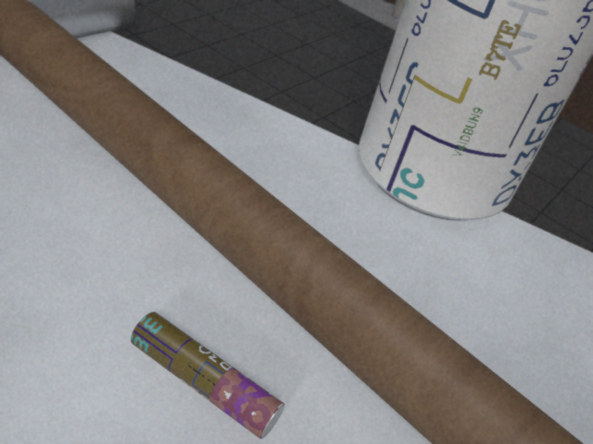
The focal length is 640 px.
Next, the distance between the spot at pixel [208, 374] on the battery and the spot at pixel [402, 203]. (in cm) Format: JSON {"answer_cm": 11.3}
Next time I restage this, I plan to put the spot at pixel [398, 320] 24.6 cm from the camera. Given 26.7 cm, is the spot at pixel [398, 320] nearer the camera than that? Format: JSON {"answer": true}
